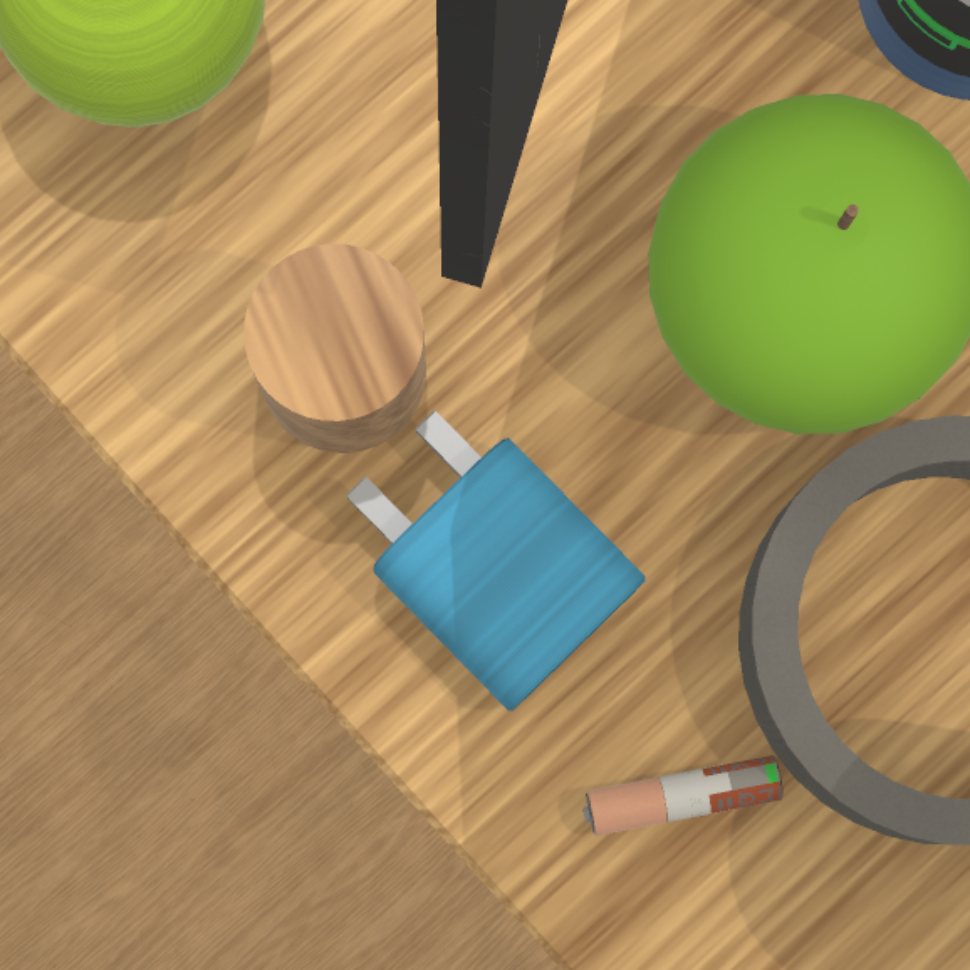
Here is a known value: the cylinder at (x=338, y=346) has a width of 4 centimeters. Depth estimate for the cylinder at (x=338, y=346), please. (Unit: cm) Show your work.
True size = 4.0 cm (as stated)
Edge pixels: (255, 375), (421, 320)
Apparent size = sqrt((421 - 255)**2 + (375 - 320)**2) = 175 px
Focal length ~ 2210 px
Depth = focal length * true size / apparent size = 2210 * 4.0 / 175 = 50.5 cm
